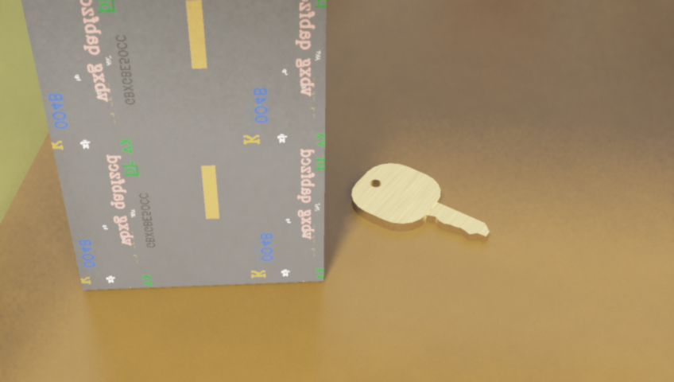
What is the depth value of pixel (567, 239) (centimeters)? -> 34.3
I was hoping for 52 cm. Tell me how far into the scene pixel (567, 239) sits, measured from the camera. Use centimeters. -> 34.3
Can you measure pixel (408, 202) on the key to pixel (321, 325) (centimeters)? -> 5.8
